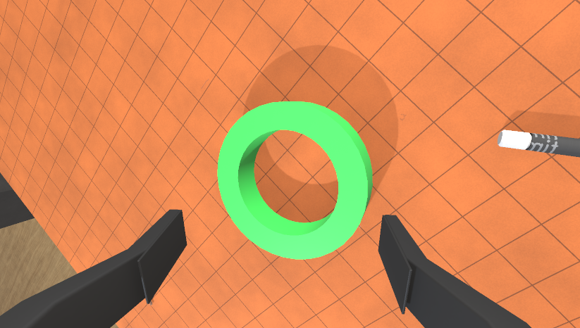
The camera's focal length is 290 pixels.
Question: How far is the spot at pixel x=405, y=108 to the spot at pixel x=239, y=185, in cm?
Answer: Roughly 12.7 cm in a straight line.

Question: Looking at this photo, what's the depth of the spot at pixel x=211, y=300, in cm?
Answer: That's 28.7 cm.

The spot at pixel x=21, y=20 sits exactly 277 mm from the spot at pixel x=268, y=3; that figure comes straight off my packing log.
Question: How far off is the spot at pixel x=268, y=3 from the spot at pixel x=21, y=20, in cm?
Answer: Straight line: 27.7 cm.

